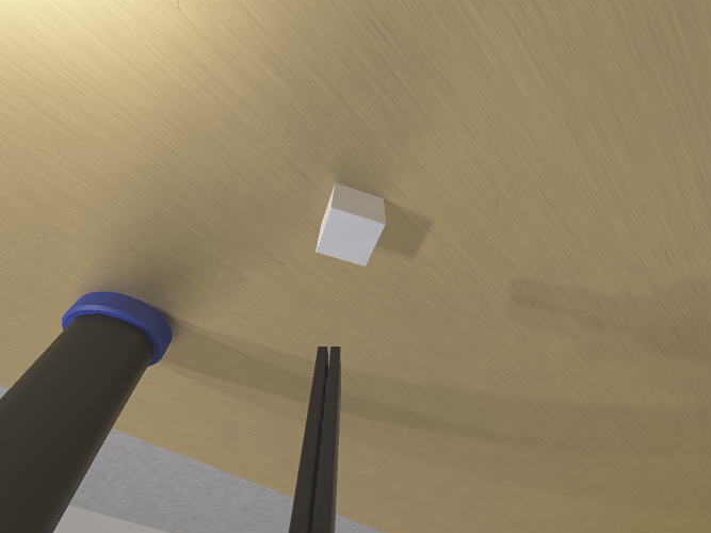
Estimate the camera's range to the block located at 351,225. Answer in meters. 0.213
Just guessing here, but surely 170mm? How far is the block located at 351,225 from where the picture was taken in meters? 0.213
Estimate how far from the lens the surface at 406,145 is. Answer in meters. 0.217
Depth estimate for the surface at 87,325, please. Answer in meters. 0.28
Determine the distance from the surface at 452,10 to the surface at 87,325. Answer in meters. 0.341
